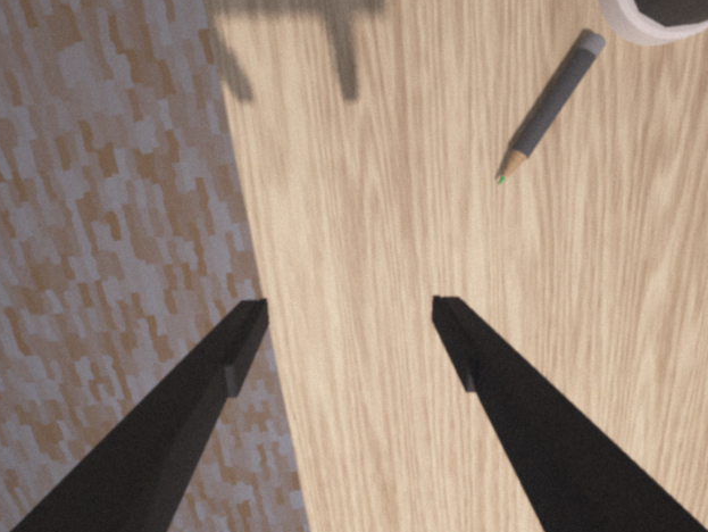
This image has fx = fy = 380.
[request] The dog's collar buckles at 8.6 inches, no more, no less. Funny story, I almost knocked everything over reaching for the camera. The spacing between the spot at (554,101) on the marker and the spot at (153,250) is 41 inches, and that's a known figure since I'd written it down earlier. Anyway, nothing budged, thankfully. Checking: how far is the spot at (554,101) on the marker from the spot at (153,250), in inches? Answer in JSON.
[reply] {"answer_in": 41}
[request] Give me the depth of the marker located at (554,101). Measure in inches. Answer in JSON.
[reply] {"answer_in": 10.2}
